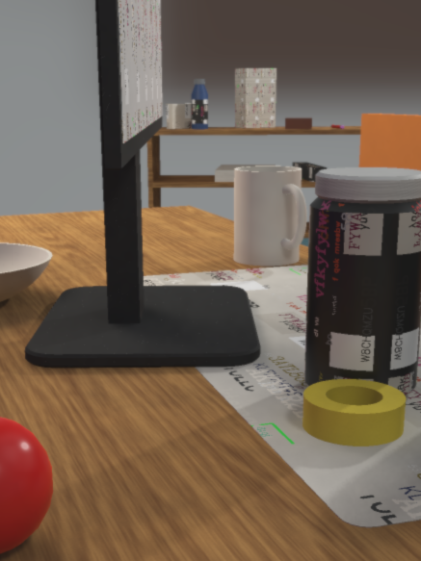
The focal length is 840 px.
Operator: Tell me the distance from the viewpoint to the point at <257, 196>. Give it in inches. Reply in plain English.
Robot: Somewhere near 36.2 in.
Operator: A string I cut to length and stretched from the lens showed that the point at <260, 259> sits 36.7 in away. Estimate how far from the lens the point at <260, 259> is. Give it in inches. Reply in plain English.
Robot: It's 36.7 in away.
